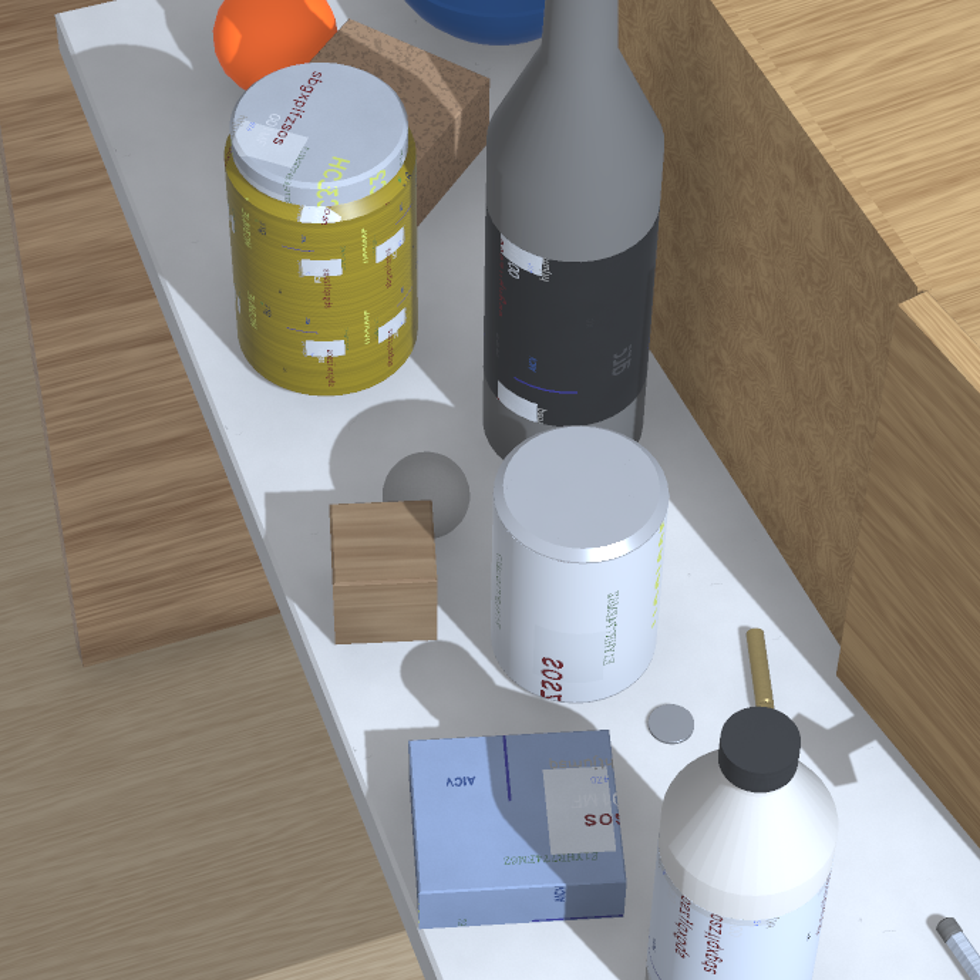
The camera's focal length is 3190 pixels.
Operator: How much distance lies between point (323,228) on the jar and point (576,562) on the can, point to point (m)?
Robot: 0.21 m
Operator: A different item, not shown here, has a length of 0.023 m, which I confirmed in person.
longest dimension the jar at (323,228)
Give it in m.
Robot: 0.16 m
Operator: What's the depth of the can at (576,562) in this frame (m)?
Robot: 1.32 m
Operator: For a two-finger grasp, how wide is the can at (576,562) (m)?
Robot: 0.07 m
